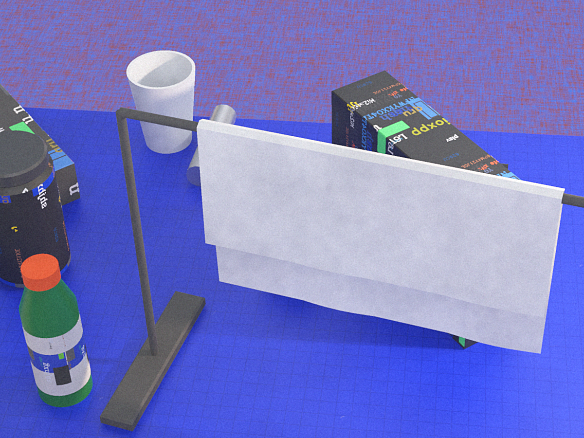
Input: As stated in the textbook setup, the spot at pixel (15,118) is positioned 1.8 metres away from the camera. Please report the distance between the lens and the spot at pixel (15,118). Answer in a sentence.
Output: It's 1.8 metres.
